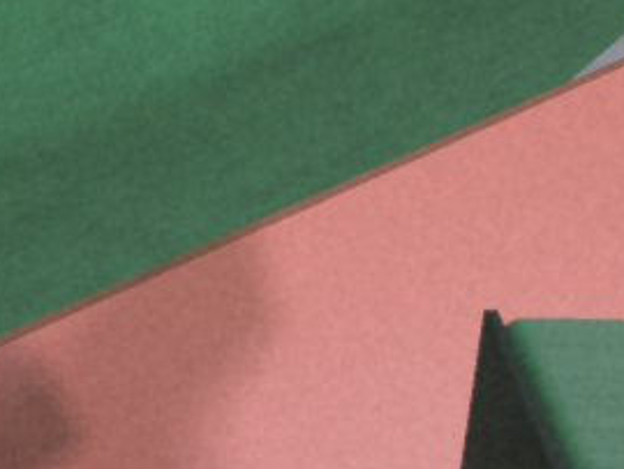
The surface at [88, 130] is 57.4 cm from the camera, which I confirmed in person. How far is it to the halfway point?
28.7 cm.

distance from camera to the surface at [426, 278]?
16.4 cm.

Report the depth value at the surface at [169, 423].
14.7 cm.

